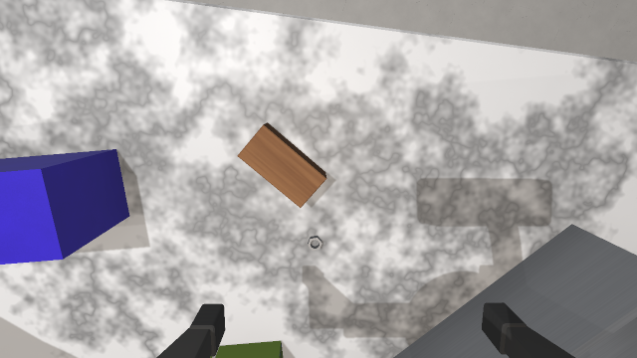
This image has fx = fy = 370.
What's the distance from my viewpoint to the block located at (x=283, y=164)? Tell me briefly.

Looks like 245 millimeters.

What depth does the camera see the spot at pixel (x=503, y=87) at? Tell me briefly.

The depth is 261 millimeters.

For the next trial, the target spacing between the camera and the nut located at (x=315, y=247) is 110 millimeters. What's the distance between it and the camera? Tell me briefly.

281 millimeters from the camera.

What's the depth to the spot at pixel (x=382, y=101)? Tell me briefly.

I'd estimate 261 millimeters.

